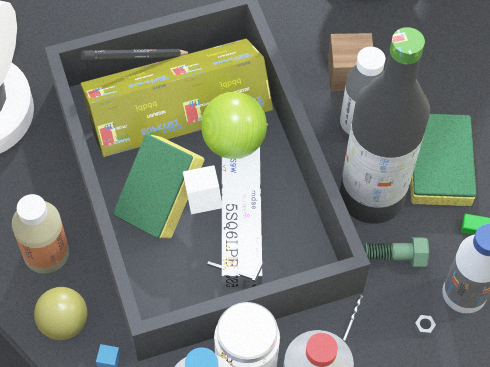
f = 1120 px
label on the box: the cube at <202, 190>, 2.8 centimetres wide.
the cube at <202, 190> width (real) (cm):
2.8
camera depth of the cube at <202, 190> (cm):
98.5
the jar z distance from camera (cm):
89.2
